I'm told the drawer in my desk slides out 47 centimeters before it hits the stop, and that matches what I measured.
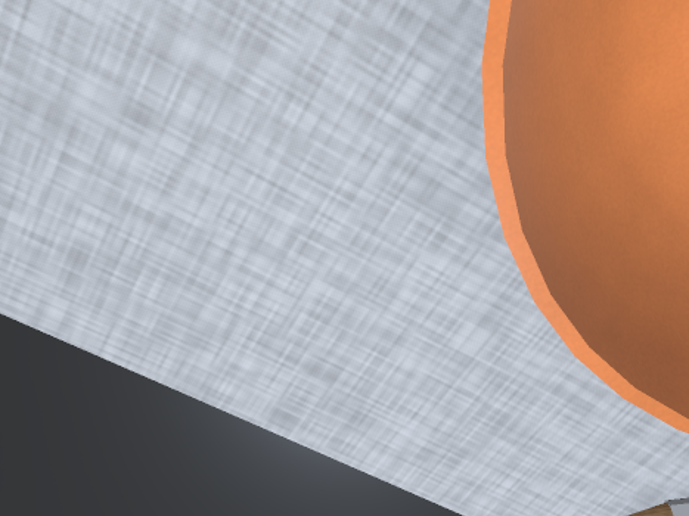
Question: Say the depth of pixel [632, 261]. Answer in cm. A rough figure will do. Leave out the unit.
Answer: 14

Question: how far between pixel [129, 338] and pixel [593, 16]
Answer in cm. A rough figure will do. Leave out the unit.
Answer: 13

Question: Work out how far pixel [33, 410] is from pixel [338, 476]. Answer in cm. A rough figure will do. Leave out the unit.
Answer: 9

